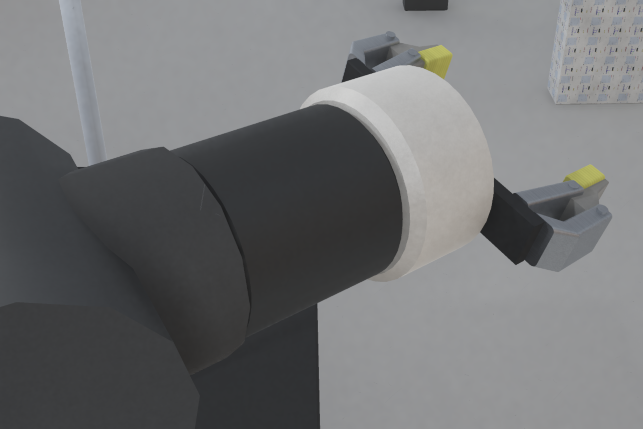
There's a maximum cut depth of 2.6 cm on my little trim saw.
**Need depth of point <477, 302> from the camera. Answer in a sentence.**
The scene depth at point <477, 302> is 163.6 cm.

